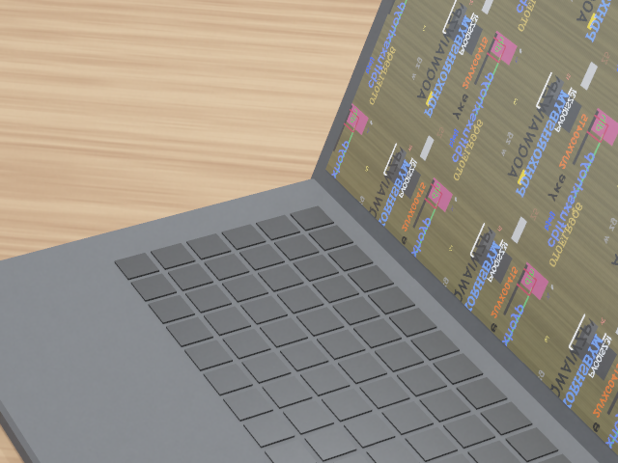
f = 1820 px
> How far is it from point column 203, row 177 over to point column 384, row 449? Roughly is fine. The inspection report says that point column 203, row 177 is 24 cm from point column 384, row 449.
The stated value is 24 cm.
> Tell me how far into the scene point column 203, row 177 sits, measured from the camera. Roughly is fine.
That's 94 cm.
